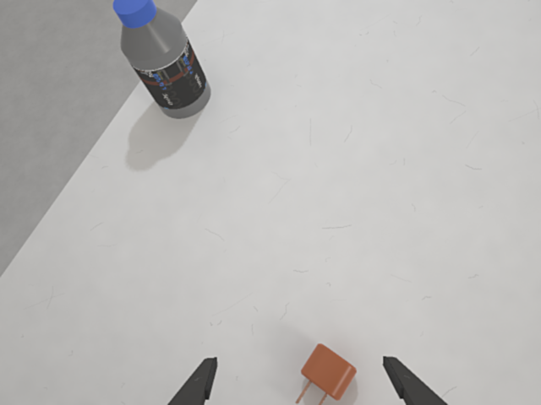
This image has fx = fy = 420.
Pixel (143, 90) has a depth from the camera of 43.4 cm.
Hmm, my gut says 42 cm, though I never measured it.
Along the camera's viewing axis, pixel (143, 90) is 43.4 cm out.
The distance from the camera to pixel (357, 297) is 30.5 cm.
